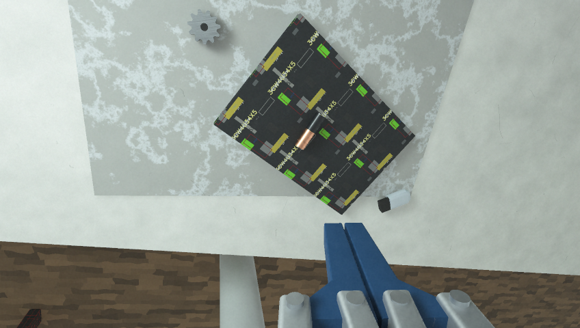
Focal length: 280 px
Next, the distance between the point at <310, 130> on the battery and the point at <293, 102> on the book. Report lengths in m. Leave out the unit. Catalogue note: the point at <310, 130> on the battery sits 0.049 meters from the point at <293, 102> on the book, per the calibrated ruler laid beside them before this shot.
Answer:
0.049
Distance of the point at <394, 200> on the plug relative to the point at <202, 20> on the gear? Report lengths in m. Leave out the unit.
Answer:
0.436
